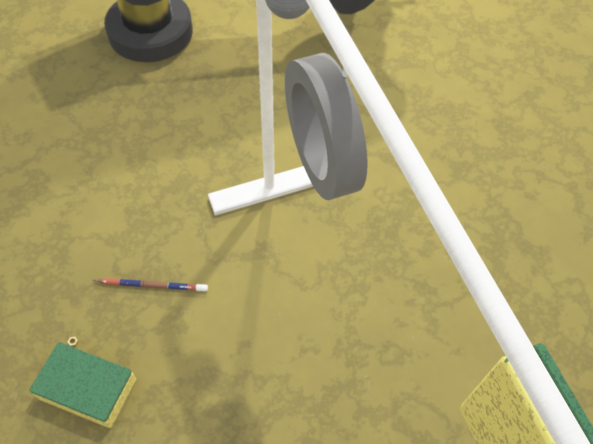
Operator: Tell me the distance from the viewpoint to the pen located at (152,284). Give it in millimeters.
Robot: 782
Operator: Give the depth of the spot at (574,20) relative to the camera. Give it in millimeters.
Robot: 1053
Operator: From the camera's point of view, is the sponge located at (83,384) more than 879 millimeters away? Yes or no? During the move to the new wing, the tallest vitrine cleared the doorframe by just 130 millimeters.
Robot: No.
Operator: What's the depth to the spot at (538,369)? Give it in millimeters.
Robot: 312
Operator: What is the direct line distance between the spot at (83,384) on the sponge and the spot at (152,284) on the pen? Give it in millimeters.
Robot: 143
